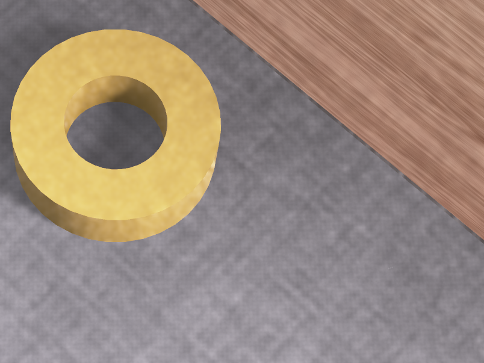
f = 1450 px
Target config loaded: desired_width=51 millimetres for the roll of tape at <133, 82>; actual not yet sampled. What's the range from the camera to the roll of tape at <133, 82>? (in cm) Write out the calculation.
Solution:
Actual size ≈ 6.4 cm
Opposite edges: (11, 135), (220, 135)
Apparent size = 220 - 11 = 209 px
Depth = focal length · actual size / apparent size = 1450 · 6.4 / 209 = 44.4 cm
